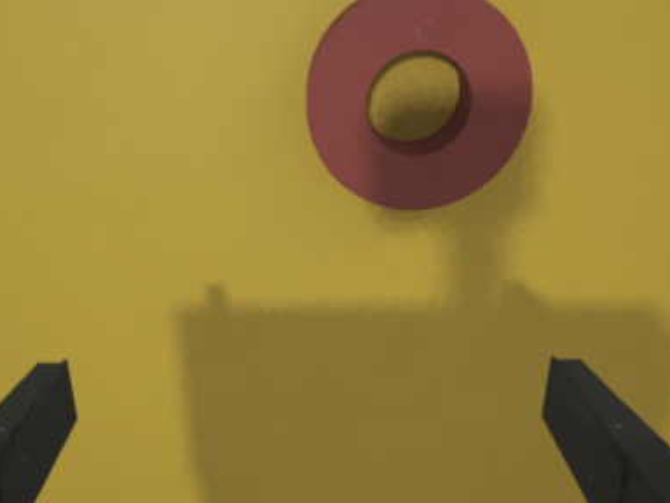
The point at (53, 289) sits 240mm from the camera.
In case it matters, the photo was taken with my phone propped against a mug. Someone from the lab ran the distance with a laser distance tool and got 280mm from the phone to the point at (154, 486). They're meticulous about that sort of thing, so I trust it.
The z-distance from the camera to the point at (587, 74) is 215mm.
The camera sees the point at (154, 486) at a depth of 280mm.
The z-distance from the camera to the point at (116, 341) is 250mm.
